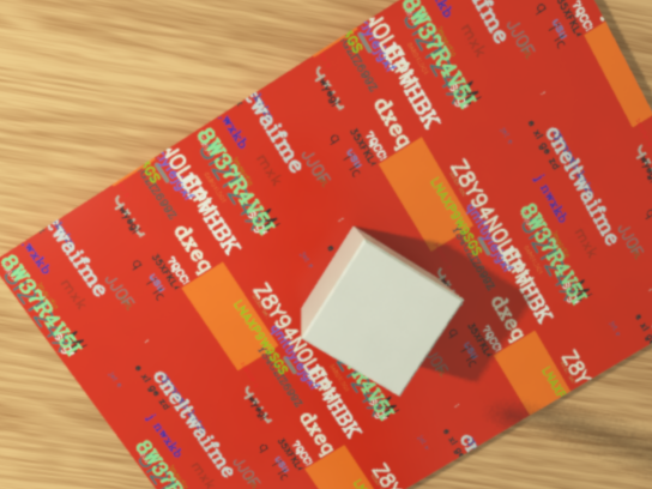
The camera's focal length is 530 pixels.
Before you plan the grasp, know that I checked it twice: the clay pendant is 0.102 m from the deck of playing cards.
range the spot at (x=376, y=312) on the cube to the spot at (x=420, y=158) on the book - 0.066 m
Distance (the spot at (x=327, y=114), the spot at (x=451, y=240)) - 0.068 m
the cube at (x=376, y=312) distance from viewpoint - 0.171 m
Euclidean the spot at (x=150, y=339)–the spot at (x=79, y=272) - 0.037 m
